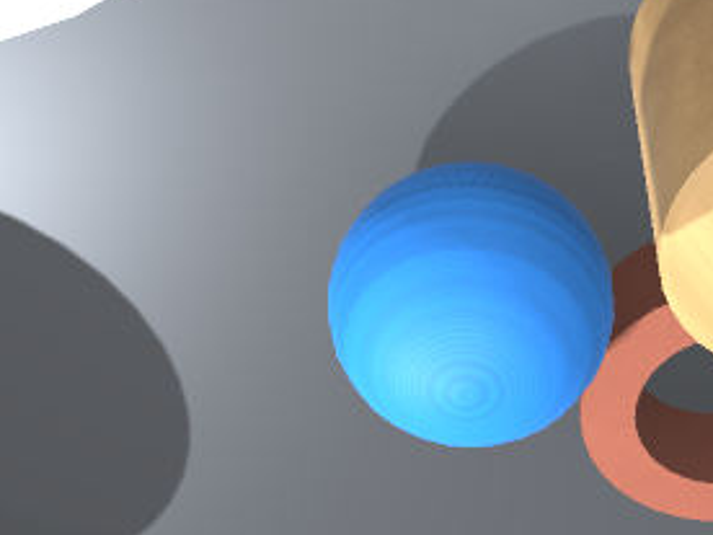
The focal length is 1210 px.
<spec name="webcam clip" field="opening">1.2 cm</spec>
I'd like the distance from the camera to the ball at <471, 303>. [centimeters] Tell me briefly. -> Estimated at 16.1 cm.
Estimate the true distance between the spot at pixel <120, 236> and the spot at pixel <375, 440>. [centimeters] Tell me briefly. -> About 5.9 cm, straight-line.
